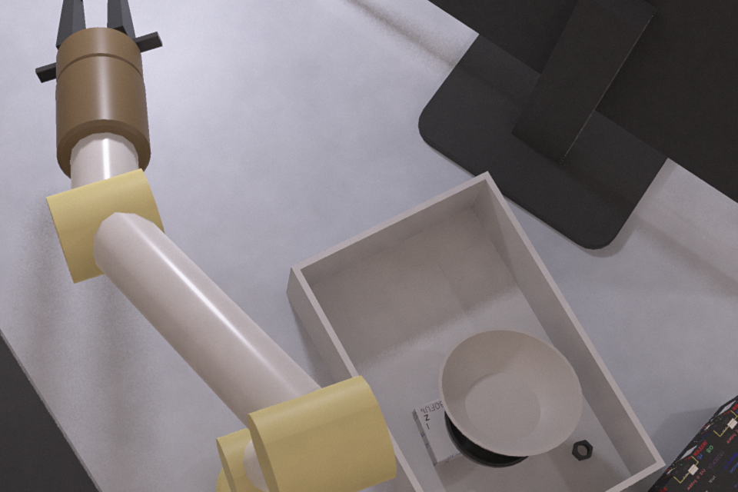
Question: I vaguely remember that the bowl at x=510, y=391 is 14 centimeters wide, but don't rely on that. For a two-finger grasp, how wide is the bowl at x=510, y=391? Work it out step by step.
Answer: Depth ~ 118.9 cm
Edges: (443, 358), (575, 424)
Span in the image = sqrt((575 - 443)**2 + (424 - 358)**2) = 148 px
Focal length ~ 1410 px
True span = depth * span in the image / focal length = 118.9 * 148 / 1410 = 12.5 cm
